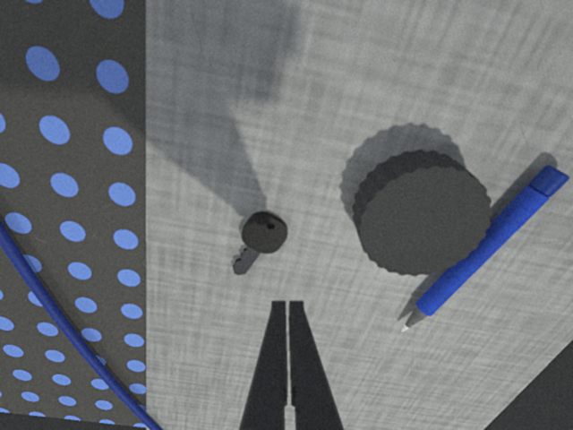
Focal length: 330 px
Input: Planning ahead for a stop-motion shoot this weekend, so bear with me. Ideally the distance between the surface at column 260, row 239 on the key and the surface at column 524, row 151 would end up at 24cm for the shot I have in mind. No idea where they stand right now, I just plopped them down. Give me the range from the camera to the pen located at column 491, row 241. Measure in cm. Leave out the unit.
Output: 15.9
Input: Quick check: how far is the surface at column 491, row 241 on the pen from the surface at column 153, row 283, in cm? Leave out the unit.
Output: 17.9
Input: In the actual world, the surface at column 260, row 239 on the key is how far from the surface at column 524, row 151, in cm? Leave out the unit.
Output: 12.7
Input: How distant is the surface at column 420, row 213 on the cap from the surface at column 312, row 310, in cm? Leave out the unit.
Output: 9.1
